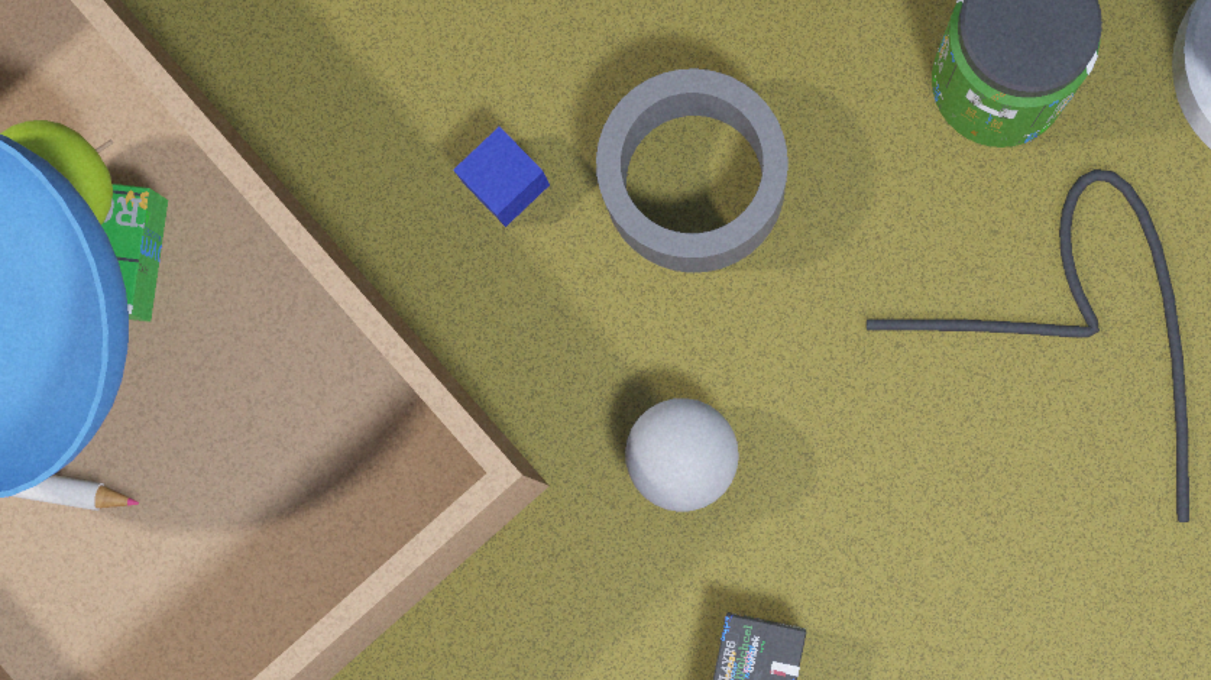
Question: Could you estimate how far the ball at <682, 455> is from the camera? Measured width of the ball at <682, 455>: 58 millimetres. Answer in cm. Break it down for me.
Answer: Real span: about 5.8 cm (as stated)
Edges: (625, 455), (737, 455)
Span in pixels = 737 - 625 = 112 px
Focal length: about 1730 px
Depth = focal length * real span / span in pixels = 1730 * 5.8 / 112 = 89.6 cm
